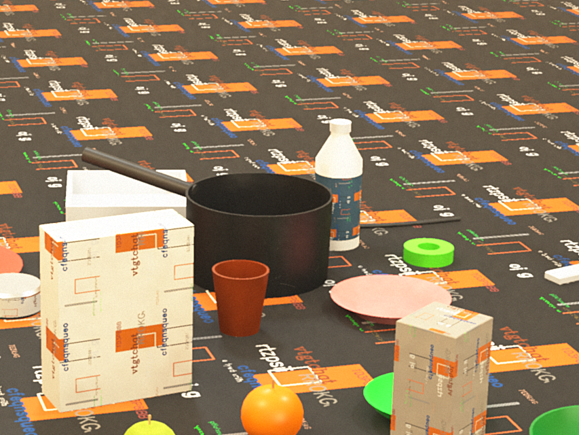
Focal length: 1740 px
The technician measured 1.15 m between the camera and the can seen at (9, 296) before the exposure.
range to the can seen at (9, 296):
1.15 m
